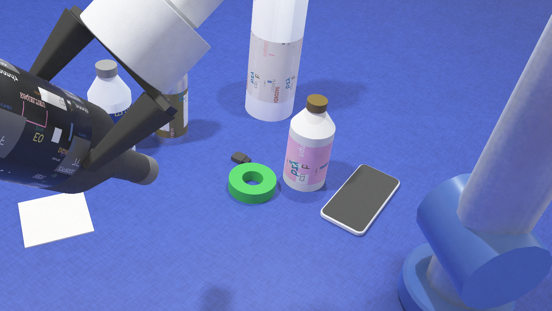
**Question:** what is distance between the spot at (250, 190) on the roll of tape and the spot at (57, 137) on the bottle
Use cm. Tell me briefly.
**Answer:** Estimated: 44.7 cm.

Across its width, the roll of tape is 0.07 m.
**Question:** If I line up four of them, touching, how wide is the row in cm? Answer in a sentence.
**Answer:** Going by the figure you gave, it's 28 cm.

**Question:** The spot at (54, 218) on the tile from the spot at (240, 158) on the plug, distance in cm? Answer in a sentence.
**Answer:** I get 28.6 cm.

